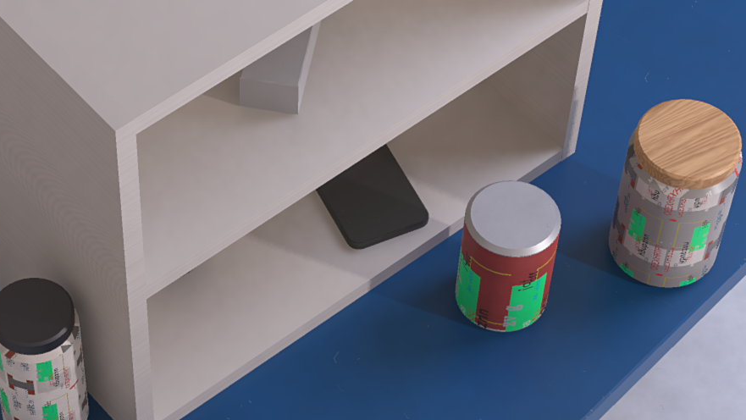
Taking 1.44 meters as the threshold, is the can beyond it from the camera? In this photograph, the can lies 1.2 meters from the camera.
No
